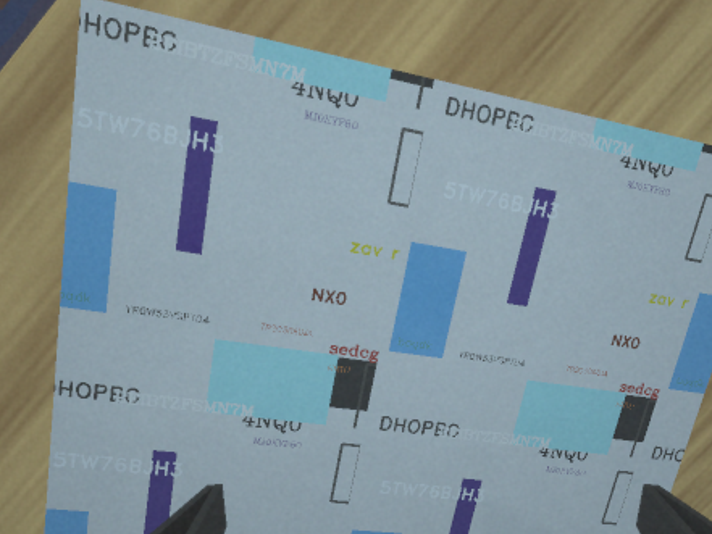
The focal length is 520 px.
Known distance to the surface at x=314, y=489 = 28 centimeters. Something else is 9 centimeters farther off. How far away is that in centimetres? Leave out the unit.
37
